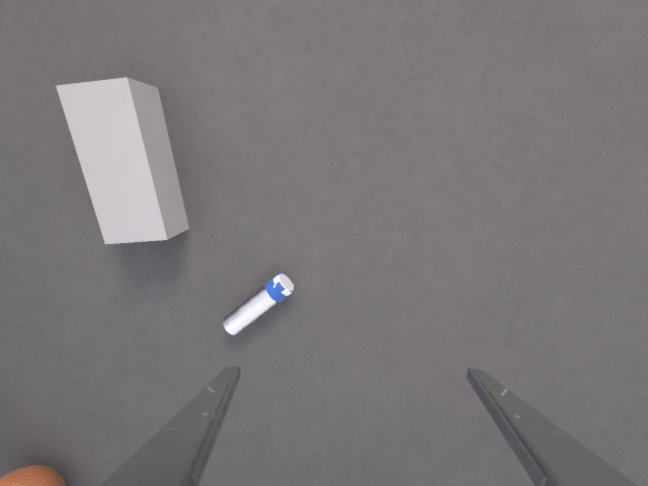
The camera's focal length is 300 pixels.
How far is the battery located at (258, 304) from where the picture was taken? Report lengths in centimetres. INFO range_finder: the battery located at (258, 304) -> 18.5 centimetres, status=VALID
18.5 centimetres
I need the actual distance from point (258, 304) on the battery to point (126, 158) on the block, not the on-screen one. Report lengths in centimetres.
approx. 10.5 centimetres
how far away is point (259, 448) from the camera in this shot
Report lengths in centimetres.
approx. 23.9 centimetres
